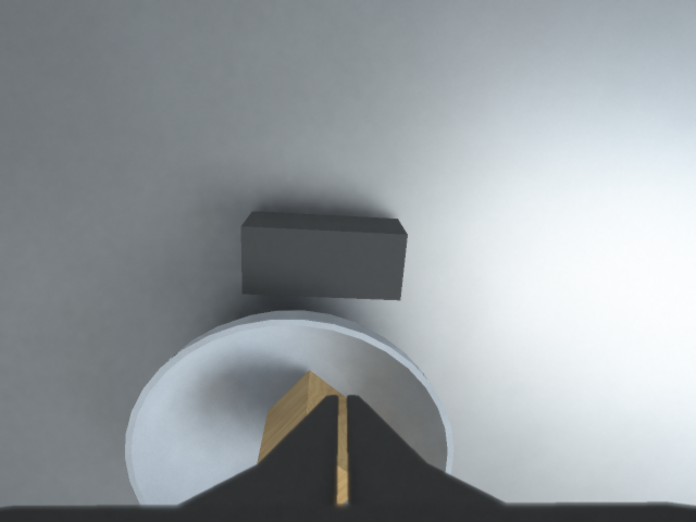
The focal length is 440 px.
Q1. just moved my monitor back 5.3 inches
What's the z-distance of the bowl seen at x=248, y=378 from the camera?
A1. Depth: 10.1 inches.

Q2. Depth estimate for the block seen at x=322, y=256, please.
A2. Estimated at 8.1 inches.

